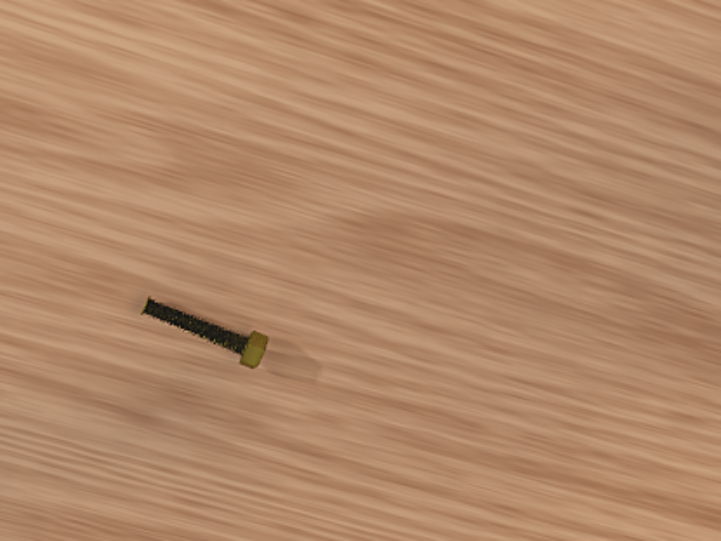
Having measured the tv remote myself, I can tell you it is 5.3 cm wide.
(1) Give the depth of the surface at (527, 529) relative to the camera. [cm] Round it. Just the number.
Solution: 22
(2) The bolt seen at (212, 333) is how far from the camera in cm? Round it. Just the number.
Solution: 19
